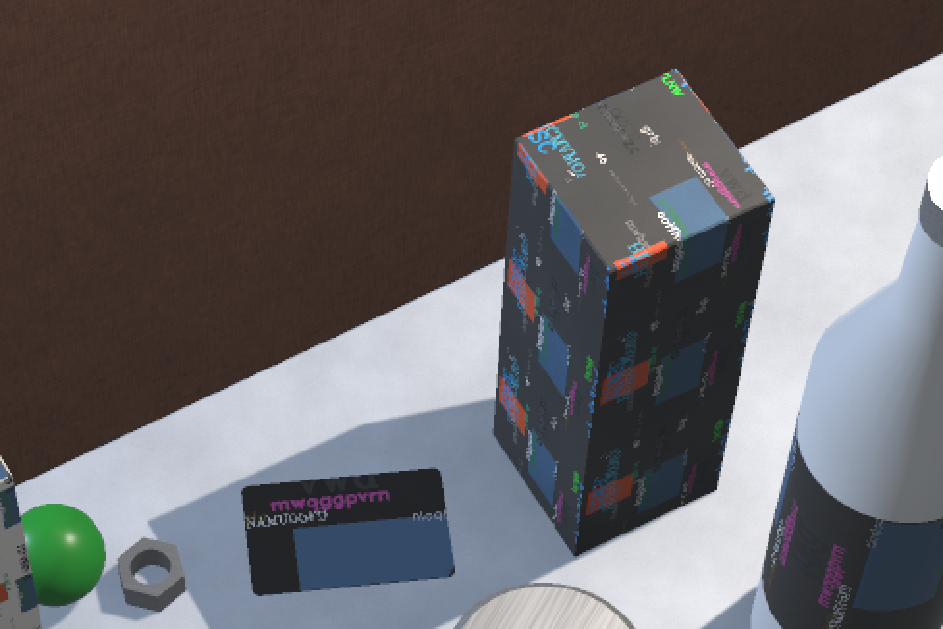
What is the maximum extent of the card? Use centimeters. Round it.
8 cm

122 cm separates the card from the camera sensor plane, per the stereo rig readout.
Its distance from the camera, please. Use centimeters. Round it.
122 cm

